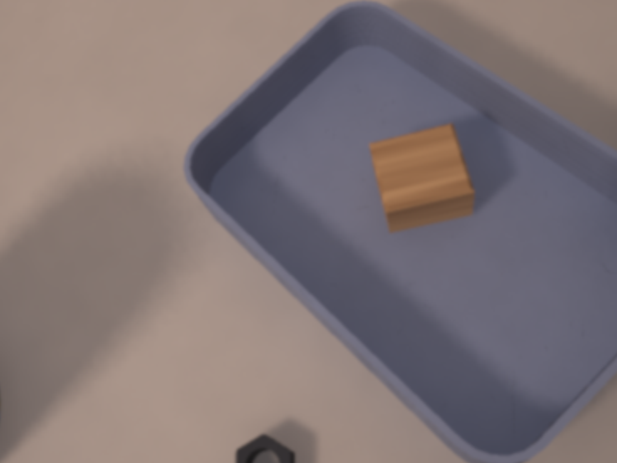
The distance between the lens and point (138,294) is 28 centimetres.
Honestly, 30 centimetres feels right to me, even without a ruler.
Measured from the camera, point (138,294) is 28 centimetres away.
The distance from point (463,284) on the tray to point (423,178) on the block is 4 centimetres.
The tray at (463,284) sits 25 centimetres from the camera.
